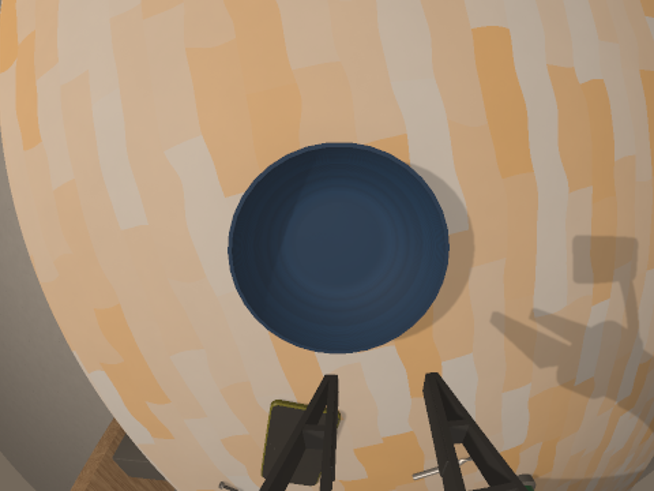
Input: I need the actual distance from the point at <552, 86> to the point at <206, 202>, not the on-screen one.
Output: The point at <552, 86> and the point at <206, 202> are 31.1 cm apart.
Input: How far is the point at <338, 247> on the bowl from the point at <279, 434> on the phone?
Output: Going straight from the point at <338, 247> on the bowl to the point at <279, 434> on the phone covers 21.8 cm.
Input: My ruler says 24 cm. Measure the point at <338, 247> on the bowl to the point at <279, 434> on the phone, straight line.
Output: The distance from the point at <338, 247> on the bowl to the point at <279, 434> on the phone is 24 cm.
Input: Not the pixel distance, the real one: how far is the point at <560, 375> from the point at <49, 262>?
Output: The 3D distance between the point at <560, 375> and the point at <49, 262> comes to 66.3 cm.
